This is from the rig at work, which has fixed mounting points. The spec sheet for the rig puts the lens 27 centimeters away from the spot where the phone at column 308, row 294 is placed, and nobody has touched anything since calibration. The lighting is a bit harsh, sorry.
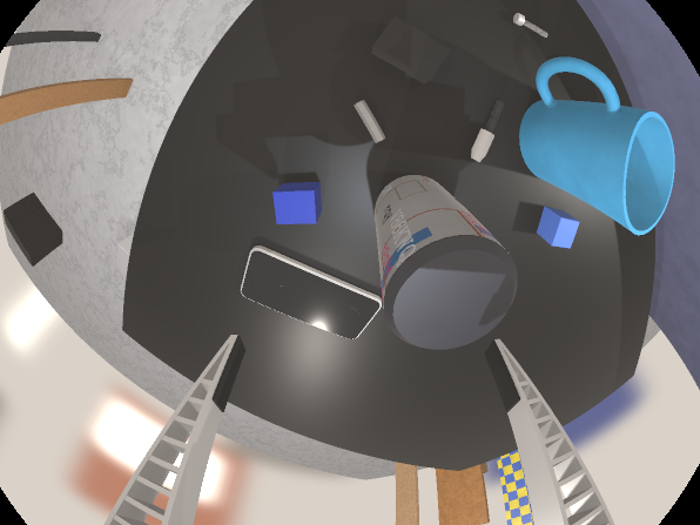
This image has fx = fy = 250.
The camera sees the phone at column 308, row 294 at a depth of 27 centimeters.
